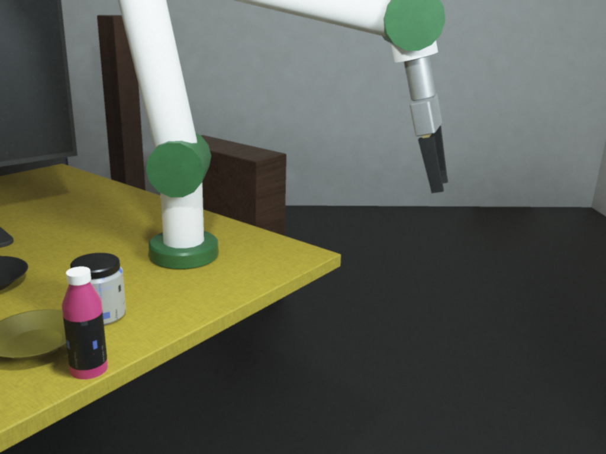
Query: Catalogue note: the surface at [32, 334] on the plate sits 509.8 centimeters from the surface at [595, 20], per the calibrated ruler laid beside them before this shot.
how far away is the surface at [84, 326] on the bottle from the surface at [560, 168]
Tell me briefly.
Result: 511.8 centimeters
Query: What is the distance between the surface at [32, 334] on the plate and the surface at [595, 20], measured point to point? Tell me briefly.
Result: 509.8 centimeters
